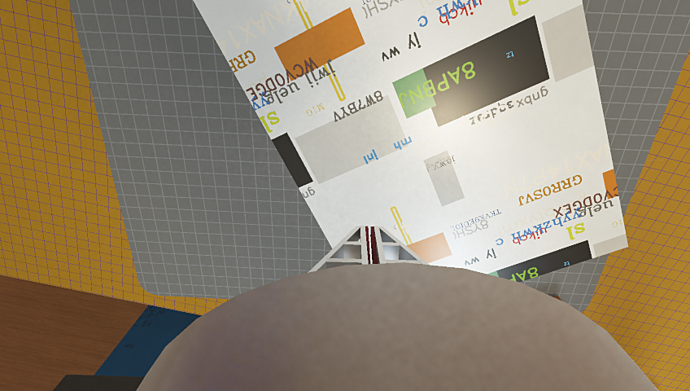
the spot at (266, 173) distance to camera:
26.4 centimetres
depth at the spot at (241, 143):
25.5 centimetres
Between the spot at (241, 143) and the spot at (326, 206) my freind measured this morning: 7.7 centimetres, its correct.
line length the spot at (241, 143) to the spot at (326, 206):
7.7 centimetres
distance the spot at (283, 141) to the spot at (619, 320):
31.9 centimetres
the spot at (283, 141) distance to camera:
25.4 centimetres
